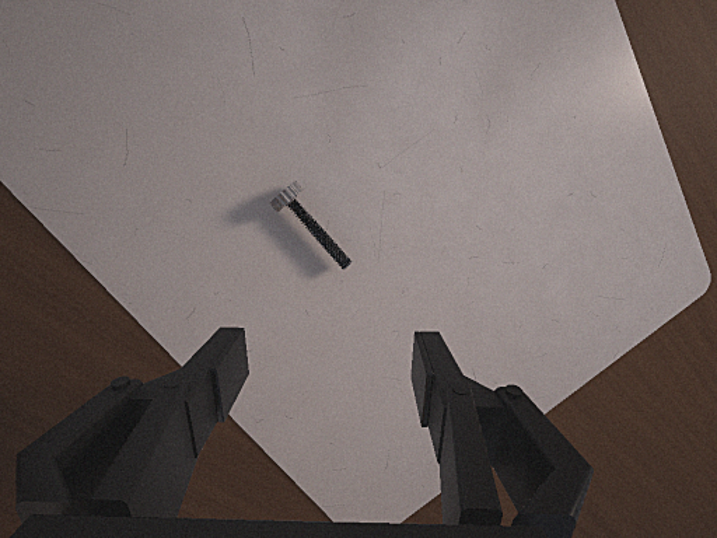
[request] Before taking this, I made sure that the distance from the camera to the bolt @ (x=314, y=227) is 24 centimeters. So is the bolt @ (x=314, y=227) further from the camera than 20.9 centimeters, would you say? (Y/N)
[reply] Y.
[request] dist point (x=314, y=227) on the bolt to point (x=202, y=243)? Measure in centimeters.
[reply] 8.3 centimeters.
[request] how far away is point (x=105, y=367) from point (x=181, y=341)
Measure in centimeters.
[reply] 5.7 centimeters.
